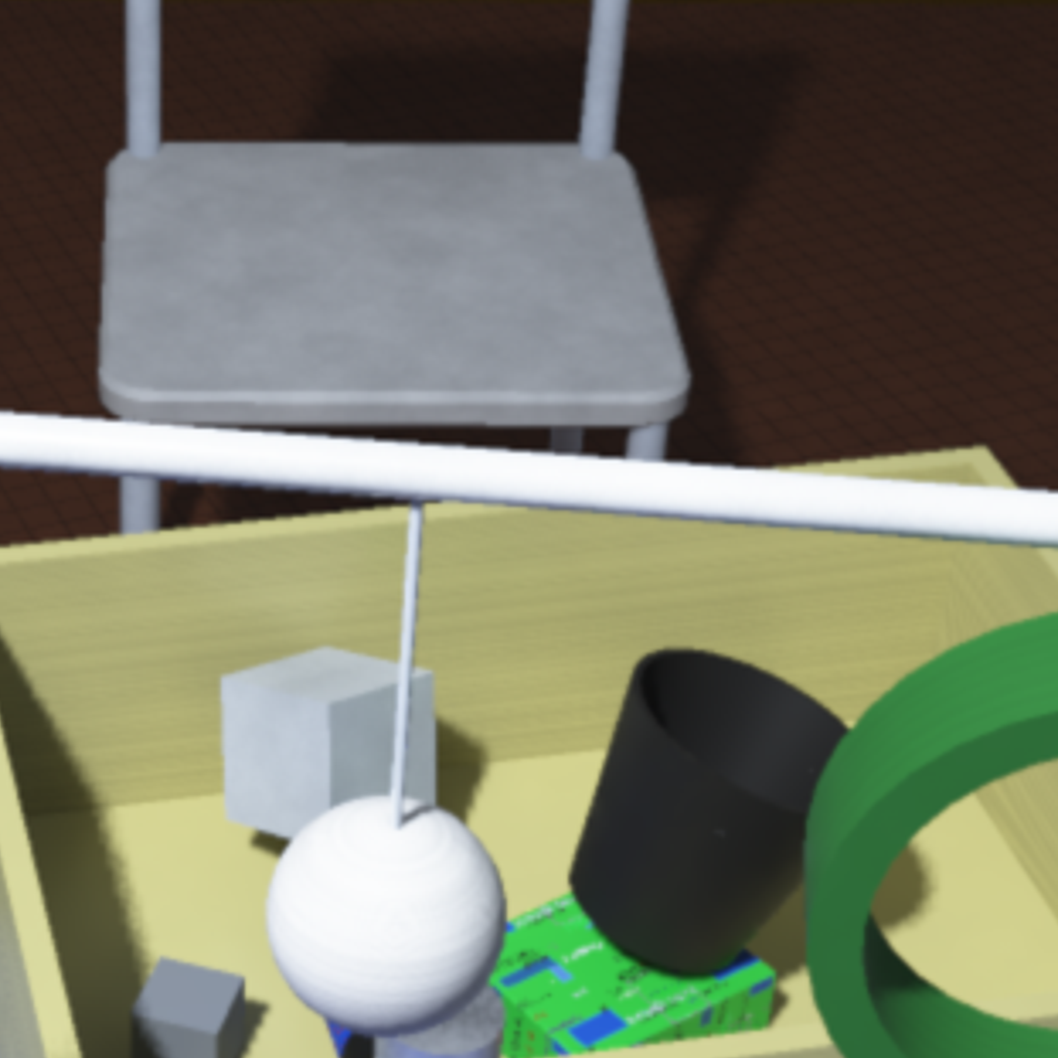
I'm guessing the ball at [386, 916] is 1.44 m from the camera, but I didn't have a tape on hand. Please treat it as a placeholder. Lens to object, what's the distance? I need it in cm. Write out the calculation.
Actual span: about 3.8 cm
Opposite edges: (267, 916), (505, 916)
Span in pixels = 505 - 267 = 238 px
Focal length: about 2910 px
Depth = focal length * actual span / span in pixels = 2910 * 3.8 / 238 = 46.5 cm
